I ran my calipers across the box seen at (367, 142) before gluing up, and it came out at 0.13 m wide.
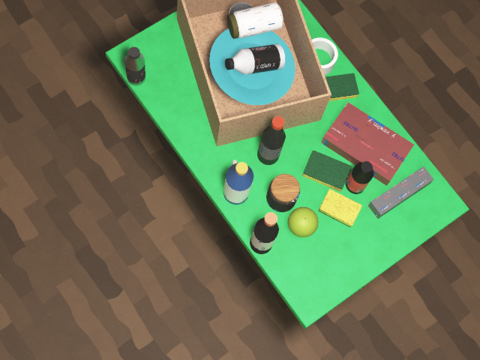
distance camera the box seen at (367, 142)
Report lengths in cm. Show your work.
True span ≈ 13.0 cm (given)
Opposite edges: (353, 163), (380, 123)
Apparent span = √((380 - 353)² + (163 - 123)²) = 48 px
Focal length ≈ 870 px
Distance = focal length · true span / apparent span = 870 · 13.0 / 48 = 235.6 cm
